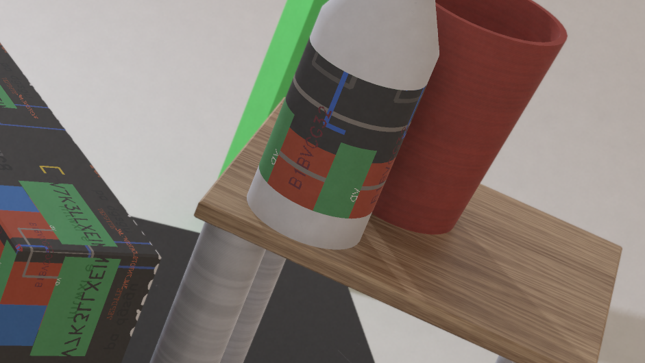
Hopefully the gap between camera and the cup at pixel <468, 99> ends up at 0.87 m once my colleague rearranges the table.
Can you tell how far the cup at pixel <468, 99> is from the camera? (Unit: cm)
79.9
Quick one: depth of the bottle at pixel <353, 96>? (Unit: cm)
75.7
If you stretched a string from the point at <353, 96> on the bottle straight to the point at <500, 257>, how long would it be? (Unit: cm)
12.5
